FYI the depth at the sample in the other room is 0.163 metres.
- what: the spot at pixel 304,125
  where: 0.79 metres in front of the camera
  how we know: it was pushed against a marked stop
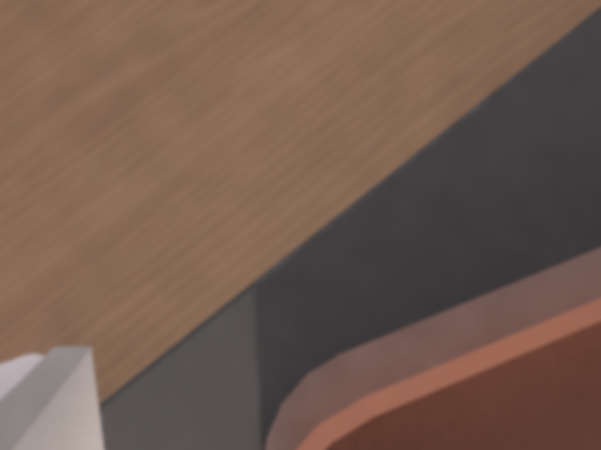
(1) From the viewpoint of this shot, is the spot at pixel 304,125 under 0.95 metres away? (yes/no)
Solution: yes
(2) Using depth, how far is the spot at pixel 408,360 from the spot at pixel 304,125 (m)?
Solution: 0.652 metres
